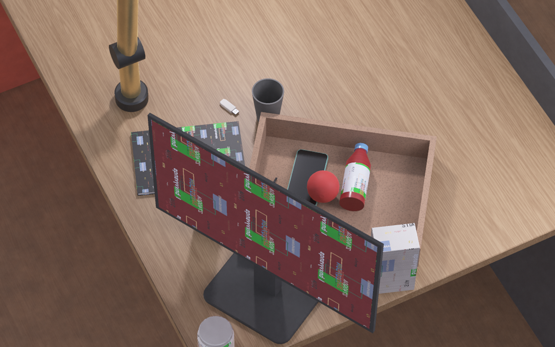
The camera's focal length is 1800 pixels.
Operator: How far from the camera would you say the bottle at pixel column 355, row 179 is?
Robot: The bottle at pixel column 355, row 179 sits about 13.1 feet away.
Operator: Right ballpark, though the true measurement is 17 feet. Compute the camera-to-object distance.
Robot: 17 feet, going by the figure you gave.
